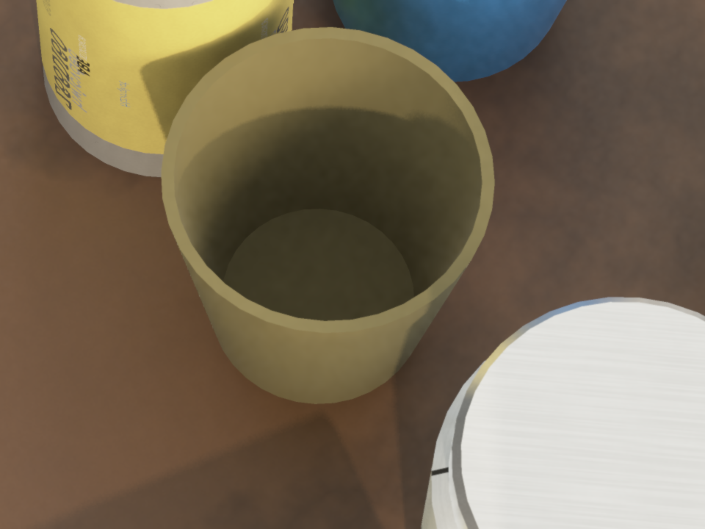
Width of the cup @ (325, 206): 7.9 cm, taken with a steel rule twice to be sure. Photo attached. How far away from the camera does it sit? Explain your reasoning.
True size = 7.9 cm (your figure)
Opposite edges: (188, 269), (488, 141)
Size in the image = √((488 − 188)² + (269 − 141)²) = 326 px
Focal length ≈ 3590 px
Distance from the camera = focal length × true size / size in the image = 3590 × 7.9 / 326 = 87.0 cm
